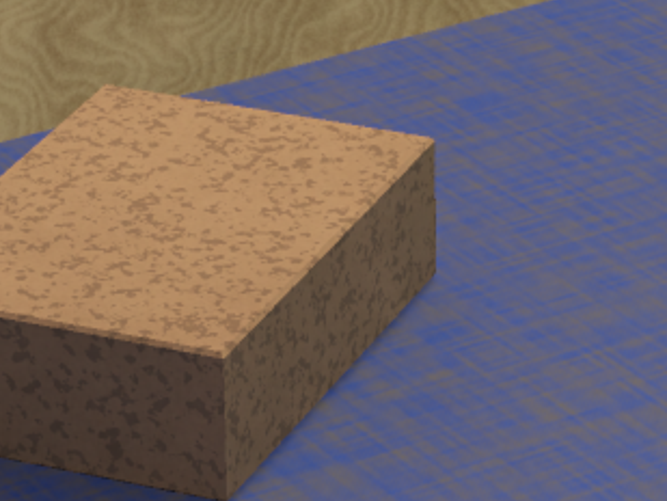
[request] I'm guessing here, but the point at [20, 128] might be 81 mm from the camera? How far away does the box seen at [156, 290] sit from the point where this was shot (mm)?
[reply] 821 mm.
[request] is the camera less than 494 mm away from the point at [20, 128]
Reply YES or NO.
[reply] NO.
